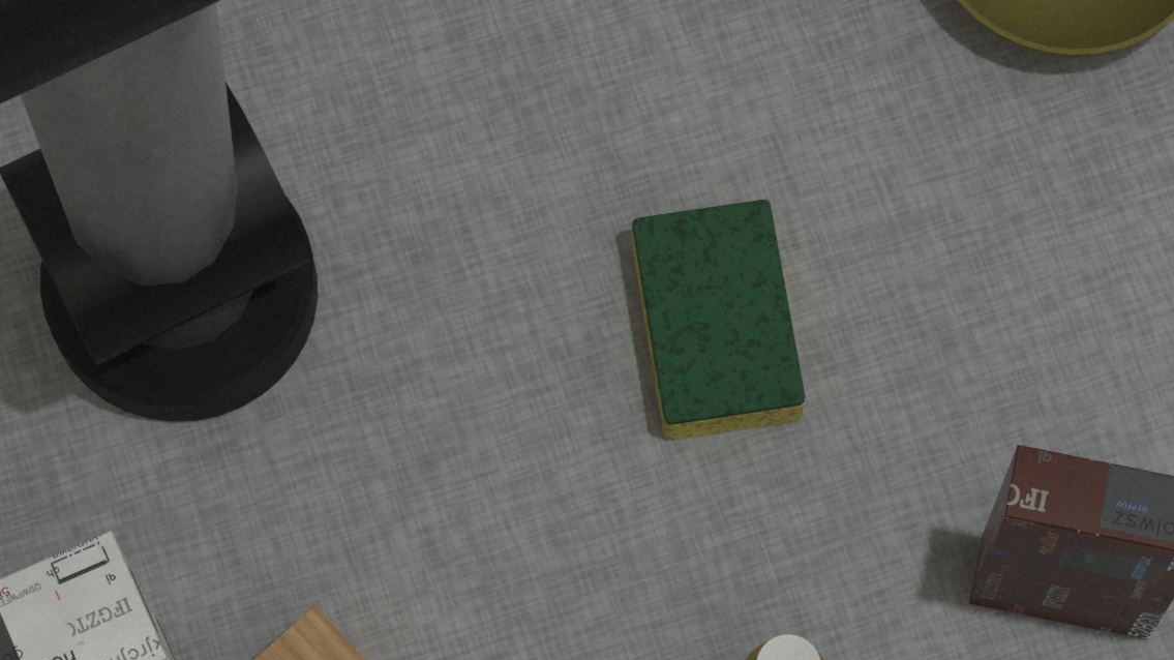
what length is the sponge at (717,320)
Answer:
0.11 m
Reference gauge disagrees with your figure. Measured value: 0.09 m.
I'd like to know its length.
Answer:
0.09 m
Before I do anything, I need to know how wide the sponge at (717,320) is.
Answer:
0.06 m
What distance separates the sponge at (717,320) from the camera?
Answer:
1.4 m
